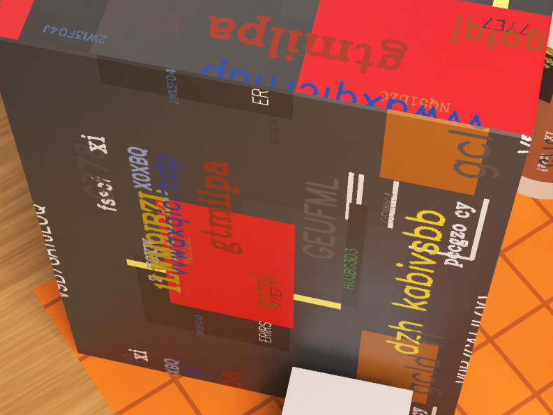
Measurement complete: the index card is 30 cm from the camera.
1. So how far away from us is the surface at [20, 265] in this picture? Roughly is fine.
63 cm
